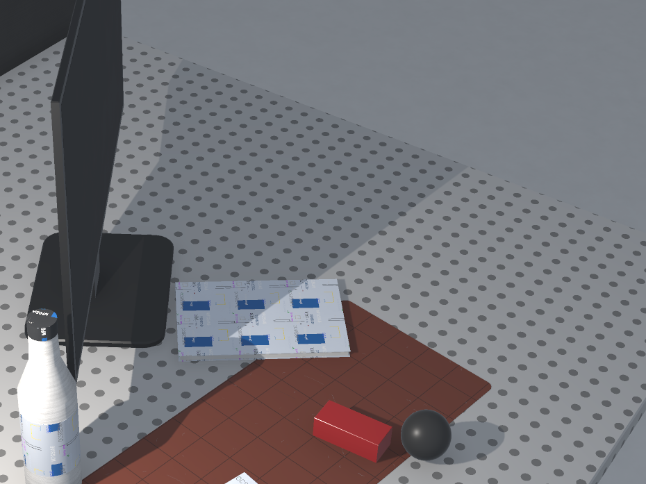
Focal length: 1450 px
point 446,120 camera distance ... 4 metres
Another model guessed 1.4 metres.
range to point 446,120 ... 4 metres
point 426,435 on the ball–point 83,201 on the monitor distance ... 0.5 metres
